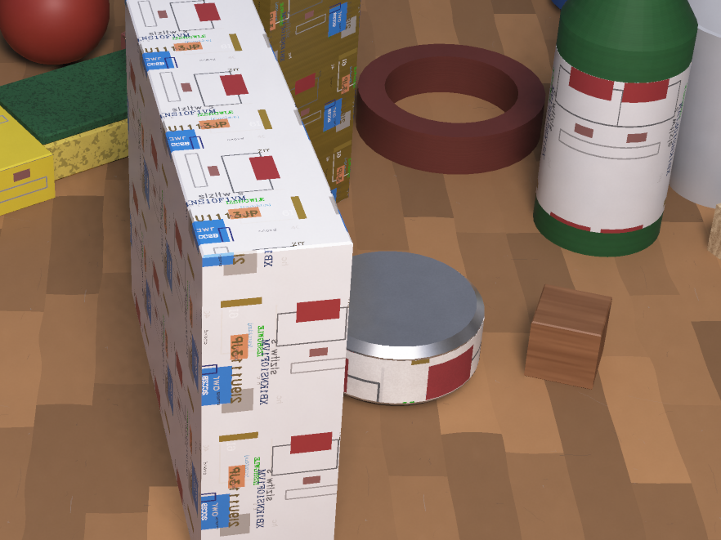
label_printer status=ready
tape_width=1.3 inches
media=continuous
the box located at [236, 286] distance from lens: 26.7 inches.
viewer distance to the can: 33.6 inches.
